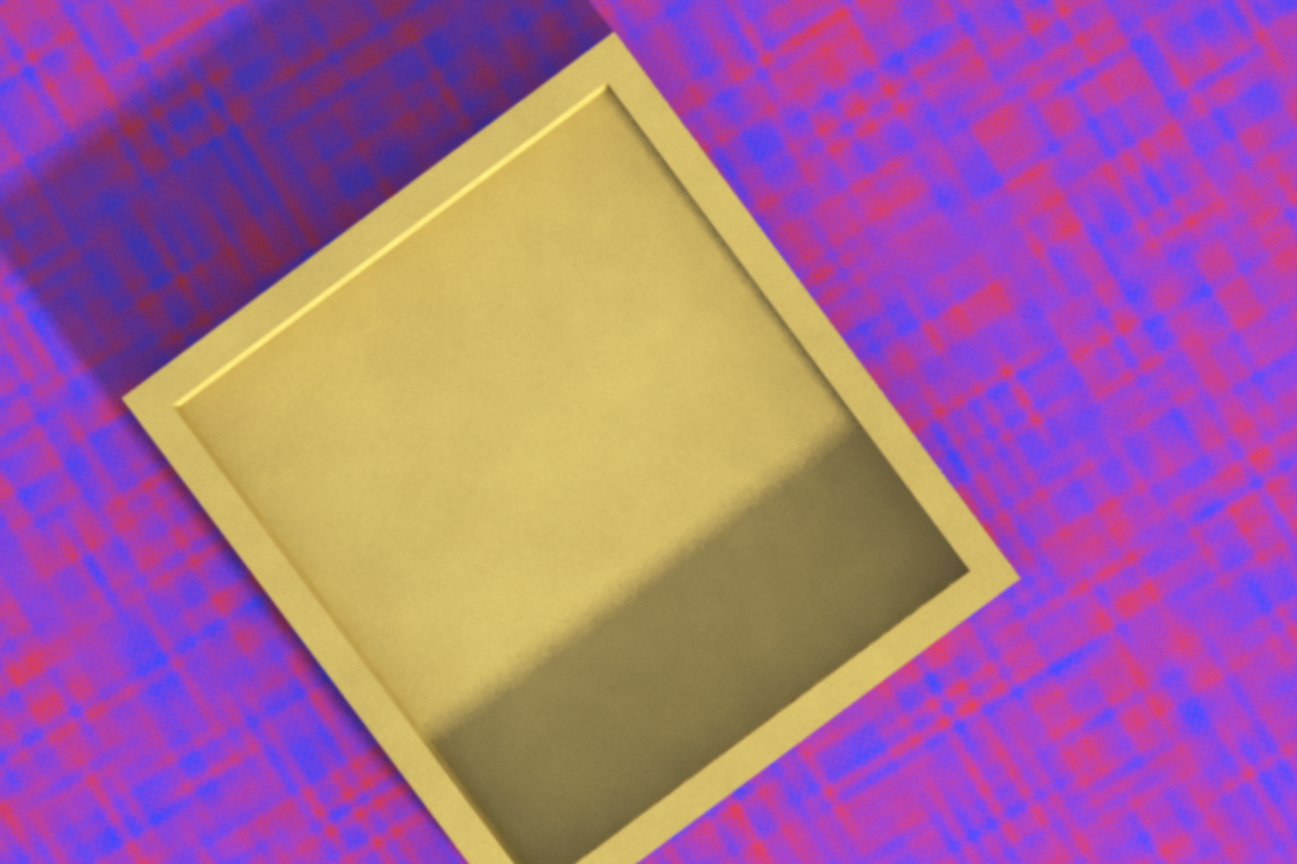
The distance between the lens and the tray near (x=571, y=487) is 1.2 m.
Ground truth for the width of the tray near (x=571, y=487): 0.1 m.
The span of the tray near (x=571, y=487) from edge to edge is 0.1 m.
